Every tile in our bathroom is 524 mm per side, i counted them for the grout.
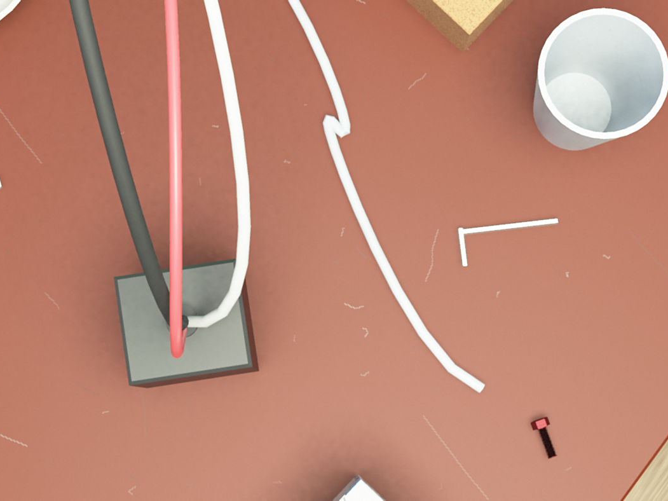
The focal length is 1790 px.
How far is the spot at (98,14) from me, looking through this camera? 1074 mm
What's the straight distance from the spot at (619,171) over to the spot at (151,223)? 280 mm
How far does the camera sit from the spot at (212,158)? 1066 mm
